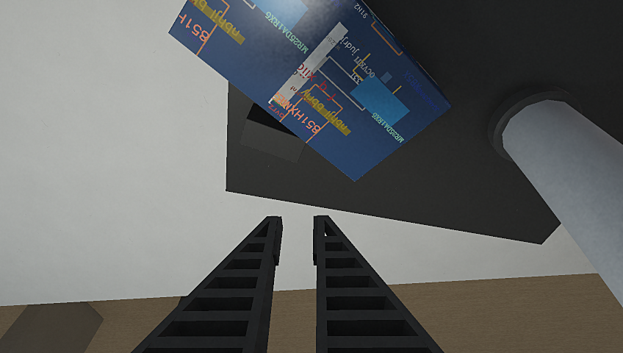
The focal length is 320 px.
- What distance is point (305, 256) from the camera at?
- That's 54cm.
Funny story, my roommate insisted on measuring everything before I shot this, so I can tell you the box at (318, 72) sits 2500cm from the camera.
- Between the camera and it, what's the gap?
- About 29cm, going by the photo. Is 2500cm a typo?
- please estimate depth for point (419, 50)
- That's 33cm.
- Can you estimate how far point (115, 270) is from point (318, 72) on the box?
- Straight line: 55cm.
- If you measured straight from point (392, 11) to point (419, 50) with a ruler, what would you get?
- Around 5cm.
